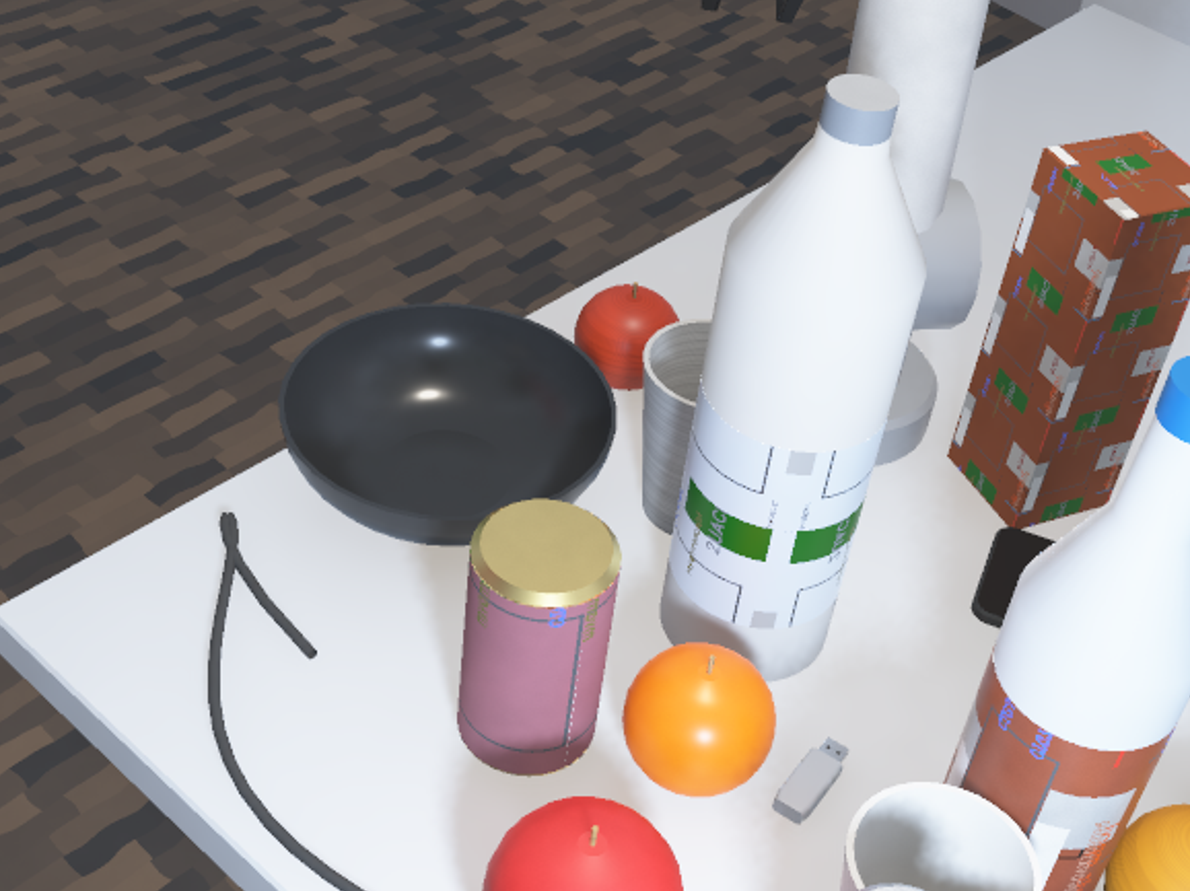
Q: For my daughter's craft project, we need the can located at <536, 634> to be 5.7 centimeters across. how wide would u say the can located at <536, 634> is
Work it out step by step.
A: Depth ≈ 74.8 cm
Opposite edges: (465, 631), (608, 643)
Size in pixels = √((608 - 465)² + (643 - 631)²) = 144 px
Focal length ≈ 1710 px
True size = depth · size in pixels / focal length = 74.8 · 144 / 1710 = 6.3 cm
